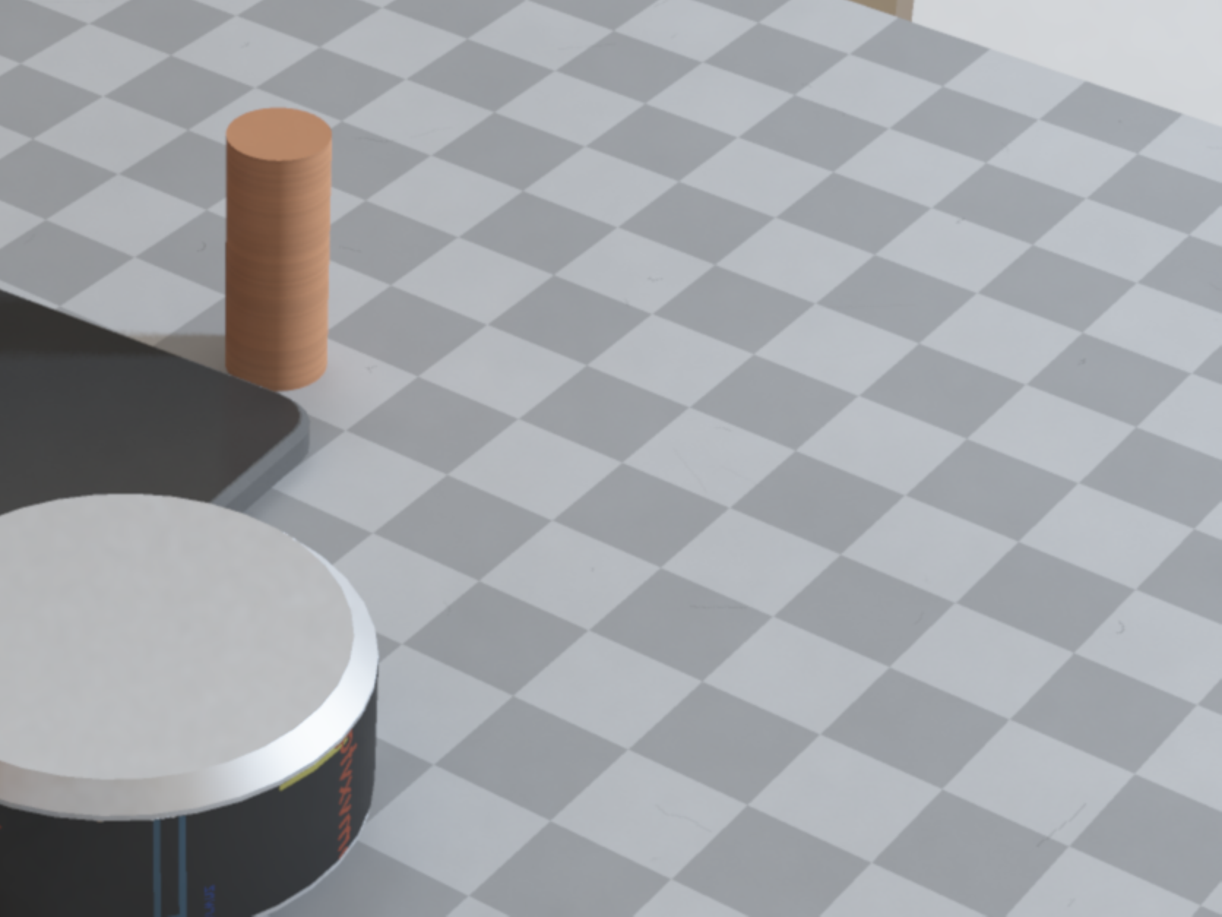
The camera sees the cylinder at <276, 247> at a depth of 29.1 inches.
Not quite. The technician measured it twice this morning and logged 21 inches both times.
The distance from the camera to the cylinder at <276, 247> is 21 inches.
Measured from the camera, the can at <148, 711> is 17.5 inches away.
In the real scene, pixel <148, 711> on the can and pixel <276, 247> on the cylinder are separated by 4.1 inches, point to point.
